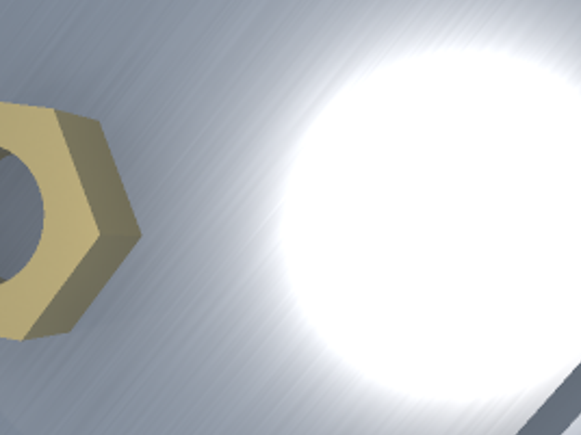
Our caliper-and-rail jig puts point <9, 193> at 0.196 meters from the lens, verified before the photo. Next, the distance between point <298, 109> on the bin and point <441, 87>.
0.022 meters

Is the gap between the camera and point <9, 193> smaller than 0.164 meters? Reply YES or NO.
NO

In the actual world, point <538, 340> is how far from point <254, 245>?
0.044 meters

